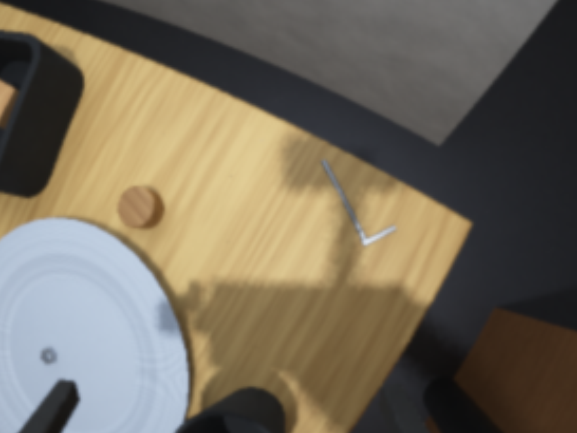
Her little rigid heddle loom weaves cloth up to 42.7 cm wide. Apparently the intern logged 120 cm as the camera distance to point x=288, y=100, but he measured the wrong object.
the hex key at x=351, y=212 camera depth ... 29.1 cm.
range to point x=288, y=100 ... 95.9 cm.
